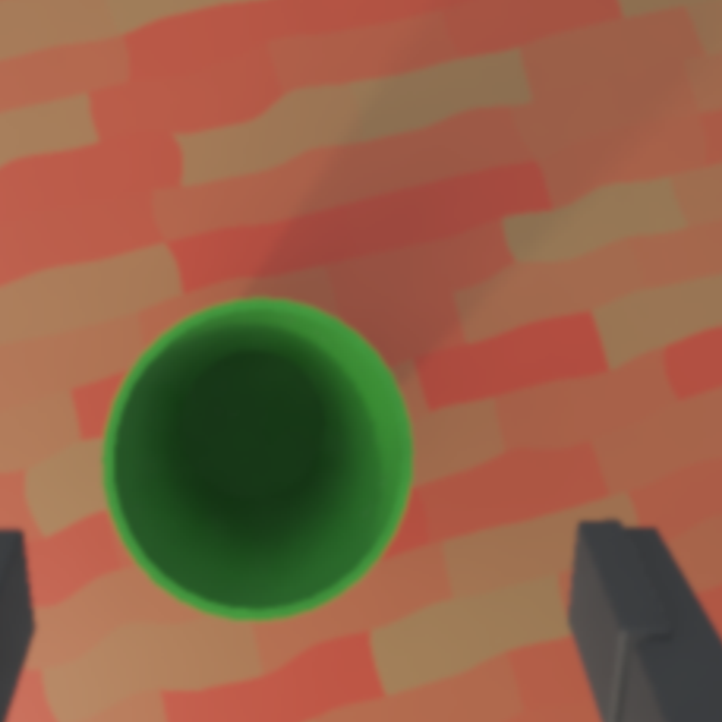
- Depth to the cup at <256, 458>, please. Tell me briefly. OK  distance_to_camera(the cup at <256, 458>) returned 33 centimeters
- 33 centimeters, going by the figure you gave.
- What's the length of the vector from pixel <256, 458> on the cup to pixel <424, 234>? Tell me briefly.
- I get 9.3 centimeters.
